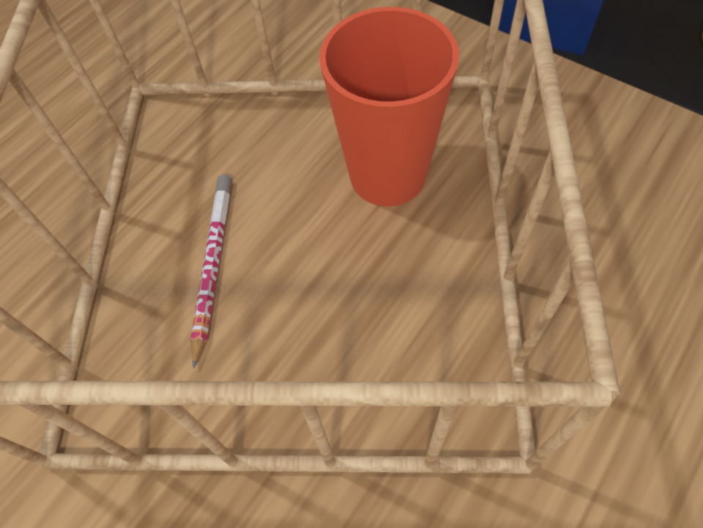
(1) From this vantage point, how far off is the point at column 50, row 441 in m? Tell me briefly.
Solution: The distance between the lens and the point at column 50, row 441 is 0.297 m.
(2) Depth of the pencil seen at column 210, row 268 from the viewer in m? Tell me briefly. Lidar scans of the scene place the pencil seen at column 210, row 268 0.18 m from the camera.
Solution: The pencil seen at column 210, row 268 sits 0.18 m from the camera.
